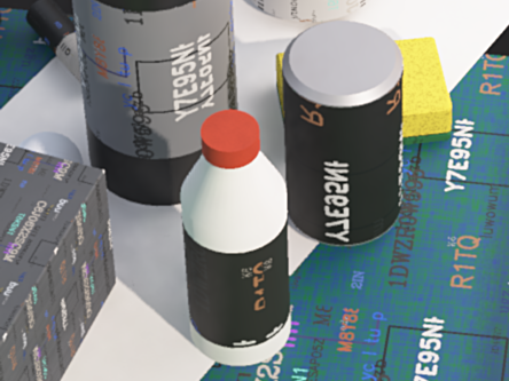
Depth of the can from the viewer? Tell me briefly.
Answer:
Looks like 1.45 meters.
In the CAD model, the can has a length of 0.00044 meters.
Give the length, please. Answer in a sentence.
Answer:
0.00044 meters can't be right. It looks like about 0.13 meters.
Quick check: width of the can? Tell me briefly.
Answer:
0.06 meters
